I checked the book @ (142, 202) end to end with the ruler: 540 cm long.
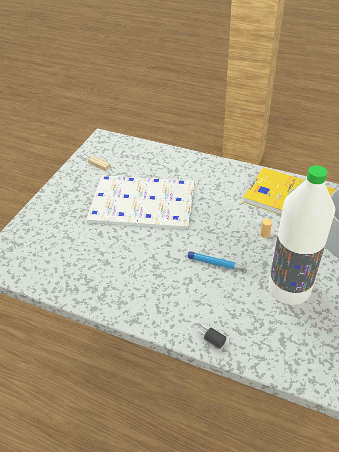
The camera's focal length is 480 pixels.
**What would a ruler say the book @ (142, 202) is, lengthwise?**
That 540 cm doesn't fit this picture. I'd estimate 24.7 cm.

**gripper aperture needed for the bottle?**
~8.6 cm.

